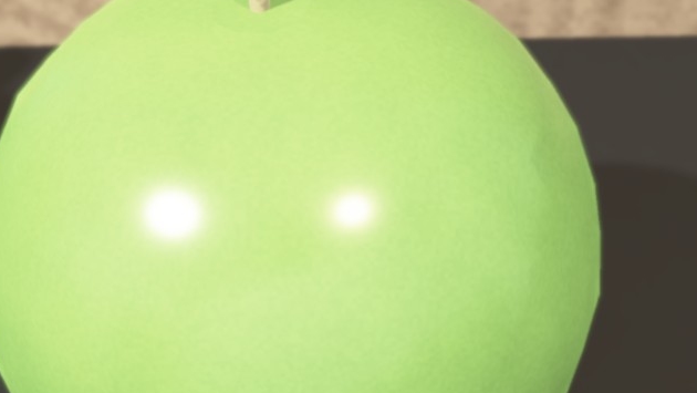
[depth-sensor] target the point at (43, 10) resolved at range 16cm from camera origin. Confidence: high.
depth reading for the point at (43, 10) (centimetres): 16
